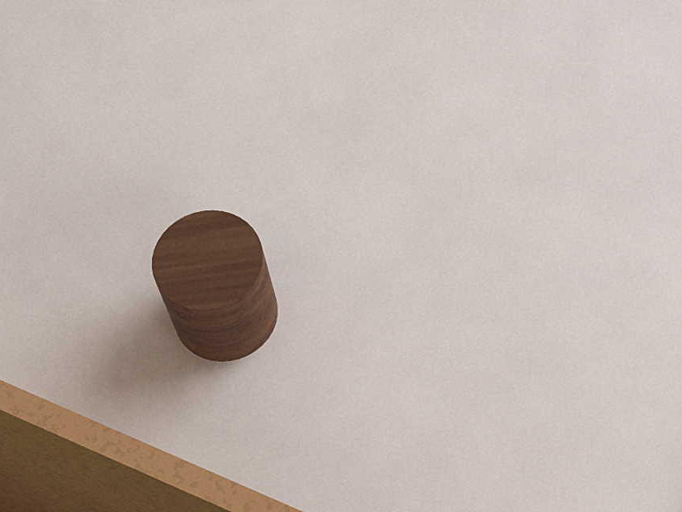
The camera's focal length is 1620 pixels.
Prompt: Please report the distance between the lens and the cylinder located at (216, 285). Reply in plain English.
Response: The cylinder located at (216, 285) is at a depth of 561 mm.

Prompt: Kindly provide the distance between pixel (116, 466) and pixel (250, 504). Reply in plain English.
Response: Straight-line distance, pixel (116, 466) to pixel (250, 504): 38 mm.

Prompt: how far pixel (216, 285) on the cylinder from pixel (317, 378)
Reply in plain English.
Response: Measured point to point, pixel (216, 285) on the cylinder and pixel (317, 378) are 57 mm apart.

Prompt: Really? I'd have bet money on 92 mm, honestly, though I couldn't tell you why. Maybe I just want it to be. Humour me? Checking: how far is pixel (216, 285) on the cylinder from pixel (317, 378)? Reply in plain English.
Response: Measured point to point, pixel (216, 285) on the cylinder and pixel (317, 378) are 57 mm apart.

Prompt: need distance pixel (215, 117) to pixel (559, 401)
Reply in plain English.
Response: The distance from pixel (215, 117) to pixel (559, 401) is 181 mm.

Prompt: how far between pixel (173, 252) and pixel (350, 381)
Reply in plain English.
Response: Between pixel (173, 252) and pixel (350, 381), the distance is 80 mm.

